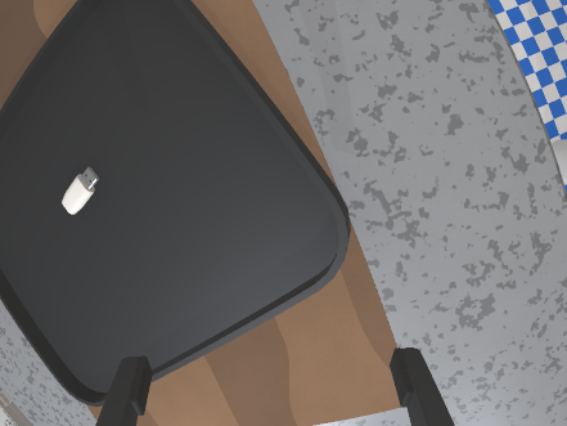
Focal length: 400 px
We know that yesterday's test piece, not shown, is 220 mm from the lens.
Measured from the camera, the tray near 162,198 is 167 mm away.
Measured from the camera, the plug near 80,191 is 169 mm away.
